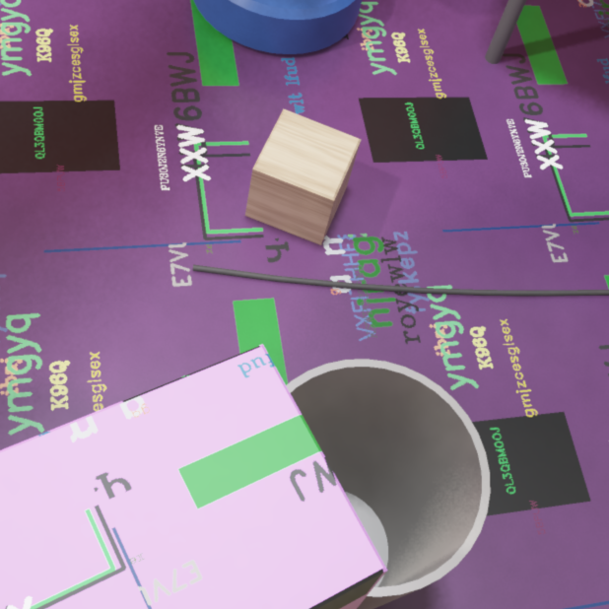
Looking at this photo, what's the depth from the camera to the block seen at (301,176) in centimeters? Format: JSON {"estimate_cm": 47.5}
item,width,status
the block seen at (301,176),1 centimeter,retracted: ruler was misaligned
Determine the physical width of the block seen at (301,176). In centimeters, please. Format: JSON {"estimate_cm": 4.4}
